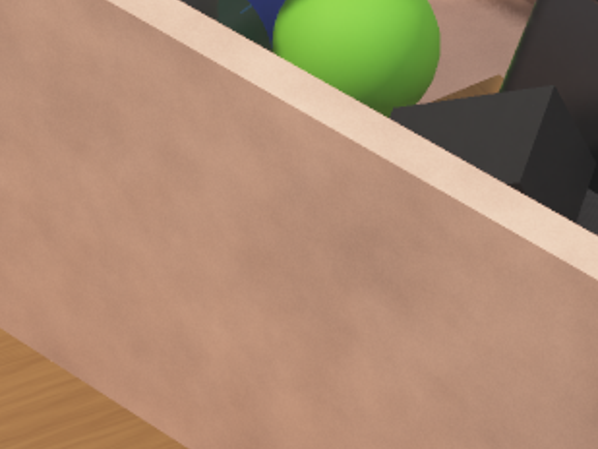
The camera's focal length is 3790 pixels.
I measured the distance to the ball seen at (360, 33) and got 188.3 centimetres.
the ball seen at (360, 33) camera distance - 188.3 centimetres
